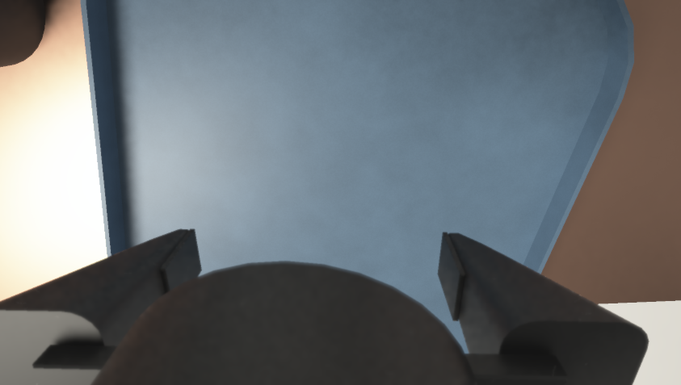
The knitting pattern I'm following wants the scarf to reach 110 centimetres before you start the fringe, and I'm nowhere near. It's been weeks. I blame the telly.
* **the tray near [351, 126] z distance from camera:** 23.5 centimetres
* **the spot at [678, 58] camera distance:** 21.6 centimetres
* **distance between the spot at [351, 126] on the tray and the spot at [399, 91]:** 3.4 centimetres
